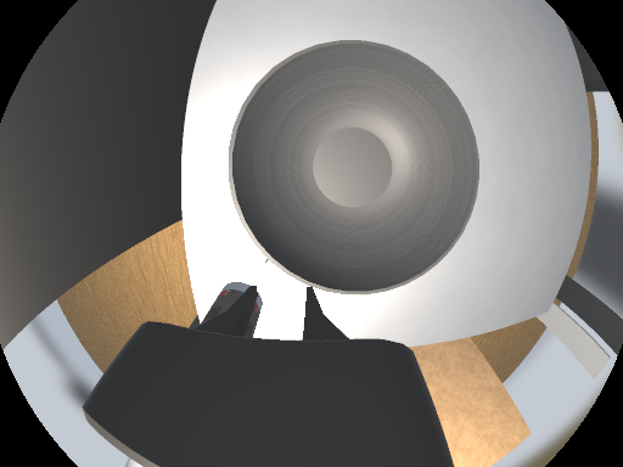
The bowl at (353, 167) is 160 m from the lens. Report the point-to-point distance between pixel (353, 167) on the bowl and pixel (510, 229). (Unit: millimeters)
Around 236mm.
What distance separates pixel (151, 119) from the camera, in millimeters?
Pixel (151, 119) sits about 398mm away.
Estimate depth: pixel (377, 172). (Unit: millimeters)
Looks like 162mm.
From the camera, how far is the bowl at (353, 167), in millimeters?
I think there's been a mix-up: it looks like 161mm, not 160 m.
